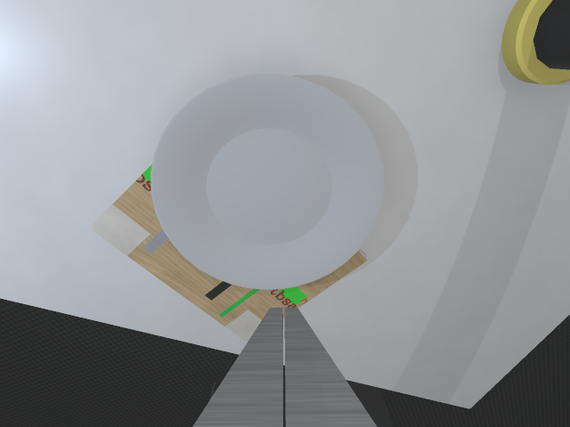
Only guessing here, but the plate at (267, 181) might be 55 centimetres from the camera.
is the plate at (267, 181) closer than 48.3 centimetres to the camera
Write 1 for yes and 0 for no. 1
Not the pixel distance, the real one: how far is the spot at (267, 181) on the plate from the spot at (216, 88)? Around 10.4 centimetres, point to point.
